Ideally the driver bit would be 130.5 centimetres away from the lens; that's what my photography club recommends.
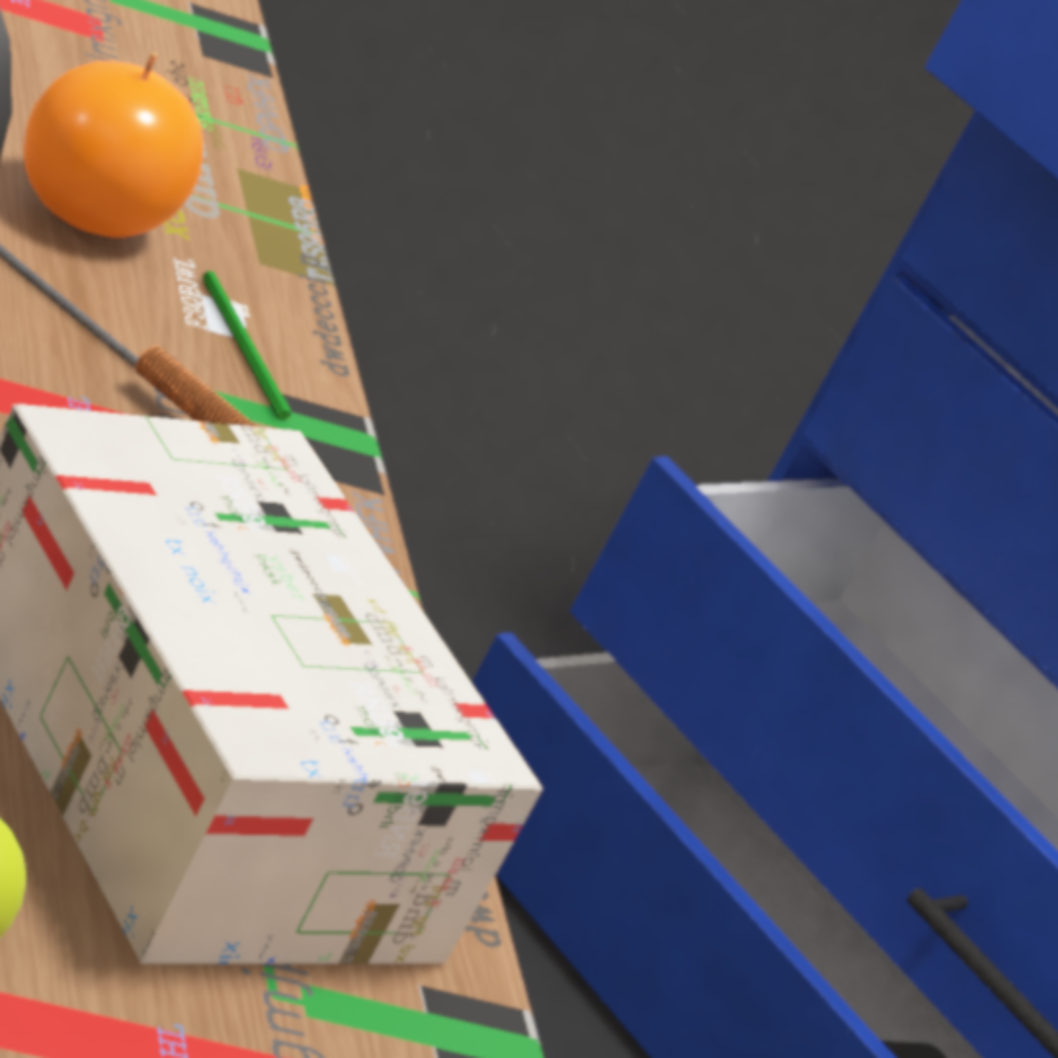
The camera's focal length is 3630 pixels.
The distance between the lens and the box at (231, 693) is 93.2 centimetres.
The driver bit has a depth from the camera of 122.9 centimetres.
